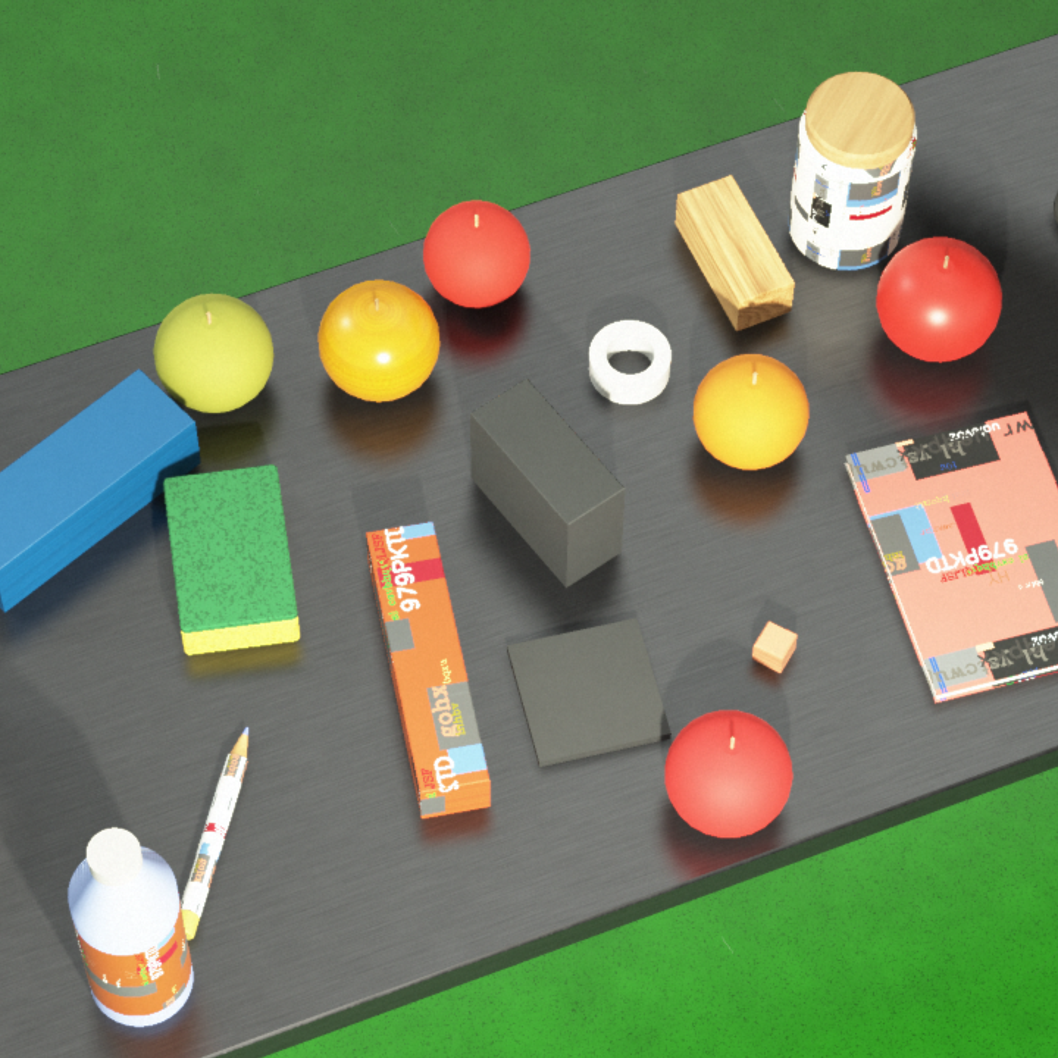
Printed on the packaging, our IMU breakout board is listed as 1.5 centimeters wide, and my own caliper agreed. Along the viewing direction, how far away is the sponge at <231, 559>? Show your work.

Physical size ≈ 7.3 cm
Edge pixels: (174, 566), (289, 551)
Apparent size = √((289 - 174)² + (566 - 551)²) = 116 px
Focal length ≈ 3540 px
Distance = focal length · physical size / apparent size = 3540 · 7.3 / 116 = 222.8 cm
